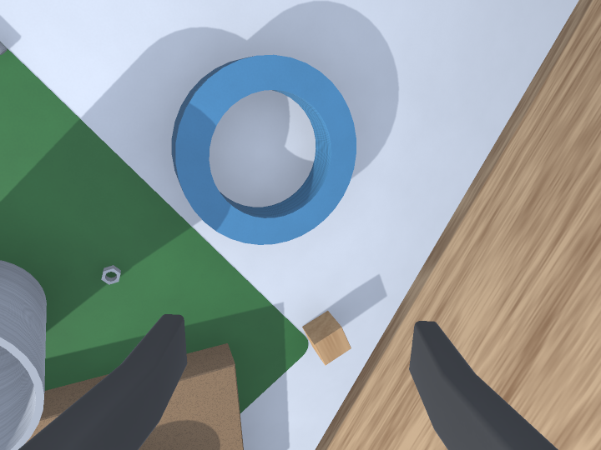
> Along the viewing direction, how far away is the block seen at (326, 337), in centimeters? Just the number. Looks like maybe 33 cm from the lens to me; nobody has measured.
29
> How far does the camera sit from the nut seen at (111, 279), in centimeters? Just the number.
24
